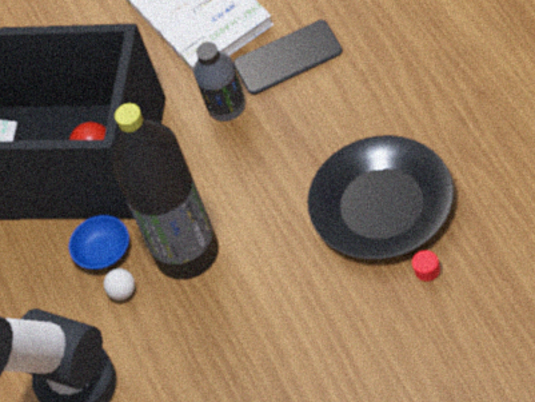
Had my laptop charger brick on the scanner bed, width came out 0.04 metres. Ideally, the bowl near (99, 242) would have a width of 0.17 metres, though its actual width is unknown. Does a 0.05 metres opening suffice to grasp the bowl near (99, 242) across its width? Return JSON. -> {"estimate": false}
